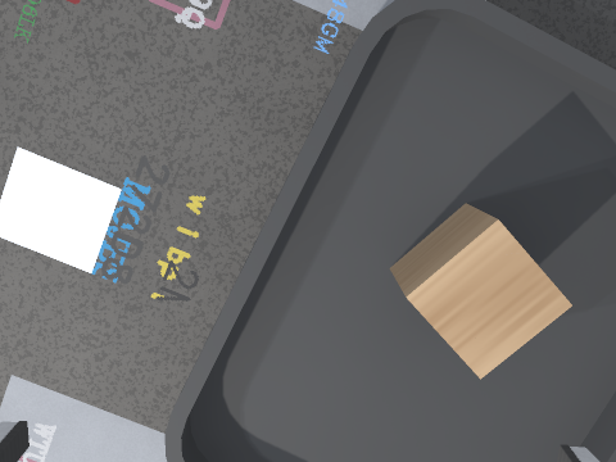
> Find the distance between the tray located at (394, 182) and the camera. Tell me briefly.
I'd say 19.7 centimetres.
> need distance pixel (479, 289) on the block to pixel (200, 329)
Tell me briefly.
The distance is about 10 centimetres.
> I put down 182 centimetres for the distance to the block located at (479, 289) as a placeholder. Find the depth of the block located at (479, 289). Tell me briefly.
Depth: 16.8 centimetres.
